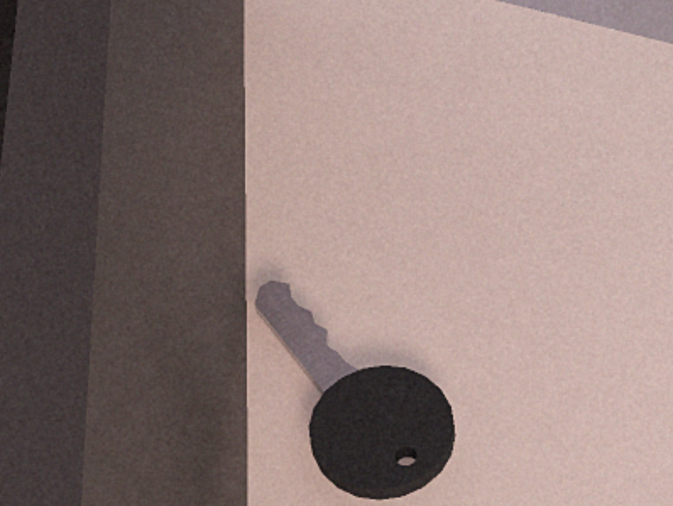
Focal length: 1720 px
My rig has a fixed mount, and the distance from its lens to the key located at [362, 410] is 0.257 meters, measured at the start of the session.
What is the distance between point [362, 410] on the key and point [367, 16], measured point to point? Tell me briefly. It comes to 0.087 meters.
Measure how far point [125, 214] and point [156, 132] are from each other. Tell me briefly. Straight line: 0.027 meters.
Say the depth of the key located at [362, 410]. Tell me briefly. Depth: 0.257 meters.
